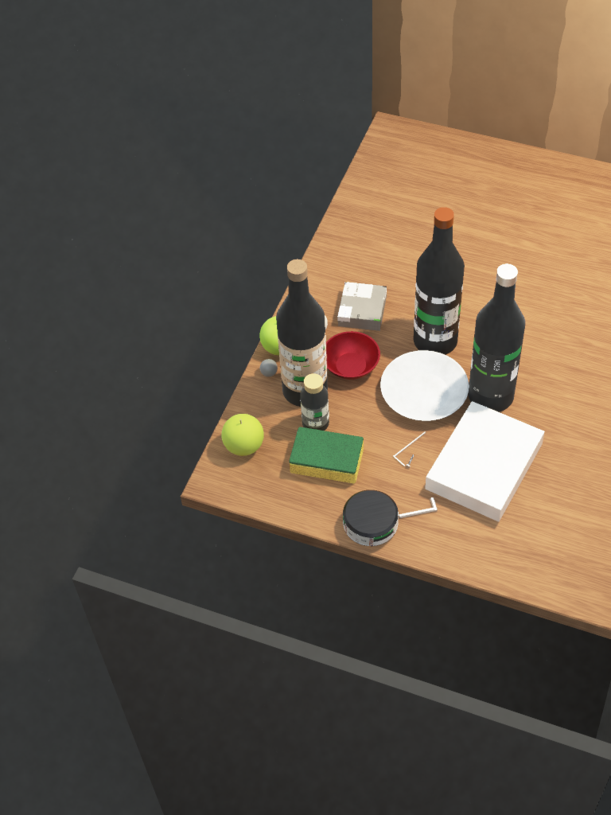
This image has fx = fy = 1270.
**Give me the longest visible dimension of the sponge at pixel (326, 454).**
0.11 m

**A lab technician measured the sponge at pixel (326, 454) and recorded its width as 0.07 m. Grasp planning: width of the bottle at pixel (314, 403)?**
0.04 m

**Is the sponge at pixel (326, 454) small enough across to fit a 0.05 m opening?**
no

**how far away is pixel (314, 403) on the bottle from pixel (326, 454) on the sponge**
0.08 m

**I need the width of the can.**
0.08 m

